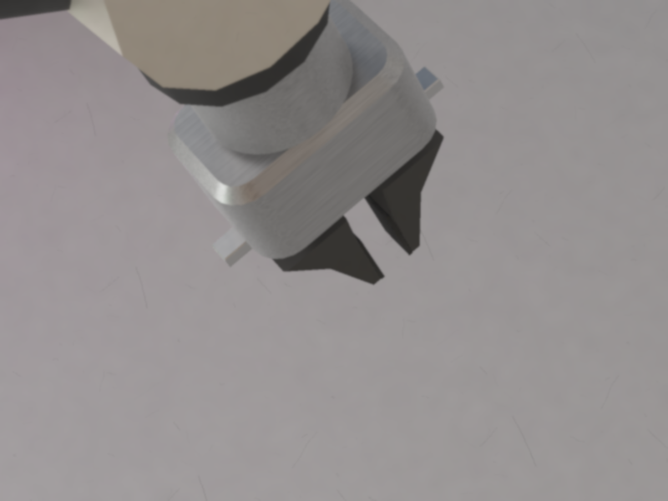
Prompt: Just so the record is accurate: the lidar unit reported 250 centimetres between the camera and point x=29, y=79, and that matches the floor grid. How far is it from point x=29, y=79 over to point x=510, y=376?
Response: 85.2 centimetres

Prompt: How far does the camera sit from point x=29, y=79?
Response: 250 centimetres

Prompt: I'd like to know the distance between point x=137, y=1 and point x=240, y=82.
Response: 8 centimetres

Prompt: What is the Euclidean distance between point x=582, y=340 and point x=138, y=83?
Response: 76.2 centimetres

